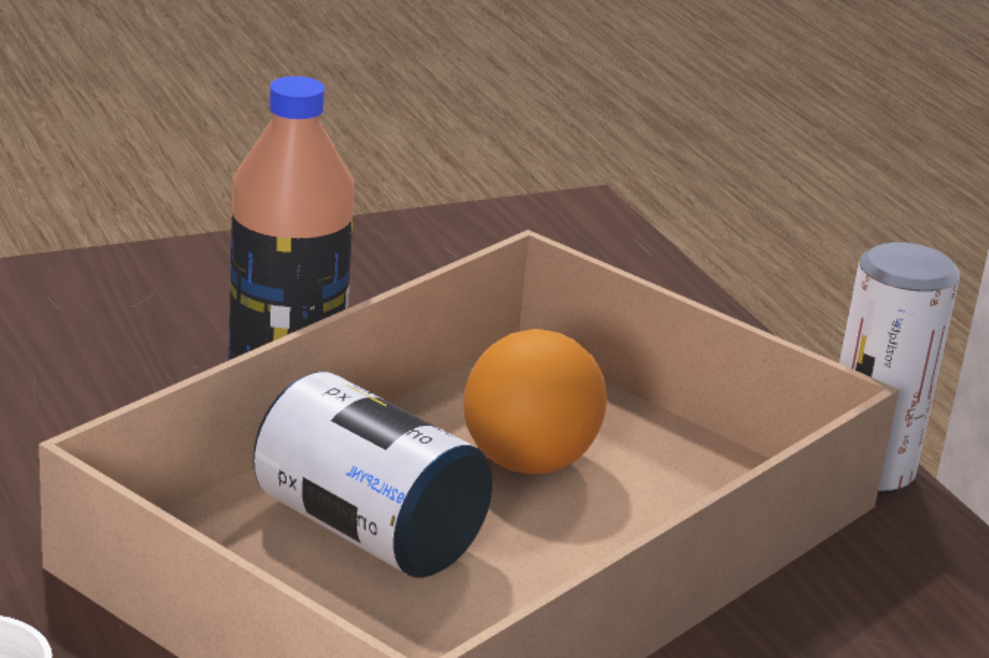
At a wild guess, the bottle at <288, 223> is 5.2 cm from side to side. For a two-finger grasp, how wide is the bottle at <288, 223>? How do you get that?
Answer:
Depth ~ 122.4 cm
Edges: (233, 217), (352, 220)
Span in pixels = sqrt((352 - 233)**2 + (220 - 217)**2) = 119 px
Focal length ~ 2180 px
Physical span = depth * span in pixels / focal length = 122.4 * 119 / 2180 = 6.7 cm
